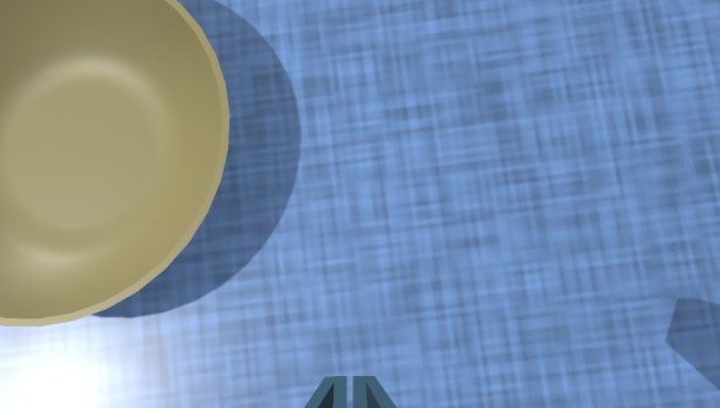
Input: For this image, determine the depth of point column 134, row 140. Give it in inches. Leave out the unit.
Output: 11.2
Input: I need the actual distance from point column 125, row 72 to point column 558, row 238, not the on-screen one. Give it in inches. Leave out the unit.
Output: 8
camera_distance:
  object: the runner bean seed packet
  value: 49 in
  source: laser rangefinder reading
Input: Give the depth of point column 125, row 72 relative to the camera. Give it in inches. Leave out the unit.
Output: 11.4
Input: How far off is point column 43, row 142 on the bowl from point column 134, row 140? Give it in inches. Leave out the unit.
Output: 1.6
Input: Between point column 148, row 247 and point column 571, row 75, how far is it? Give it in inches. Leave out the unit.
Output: 7.7
